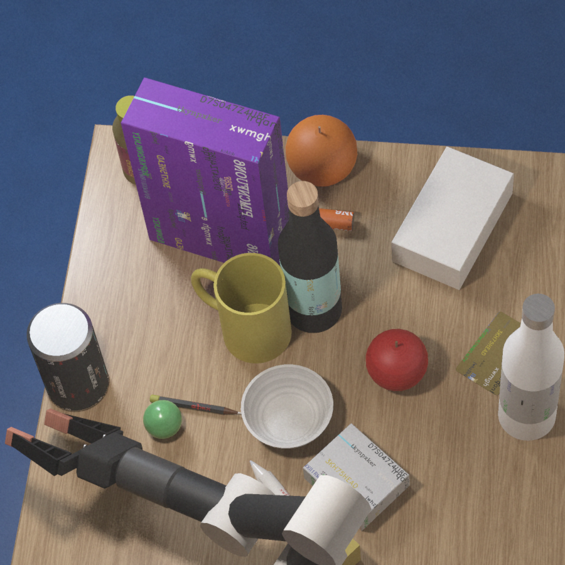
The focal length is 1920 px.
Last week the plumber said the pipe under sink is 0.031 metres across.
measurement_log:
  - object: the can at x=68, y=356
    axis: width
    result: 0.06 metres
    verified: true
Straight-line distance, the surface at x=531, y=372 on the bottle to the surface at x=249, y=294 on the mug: 0.33 metres.
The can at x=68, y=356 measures 0.06 metres across.
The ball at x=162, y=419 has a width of 0.04 metres.
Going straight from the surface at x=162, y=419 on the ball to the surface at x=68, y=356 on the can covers 0.11 metres.
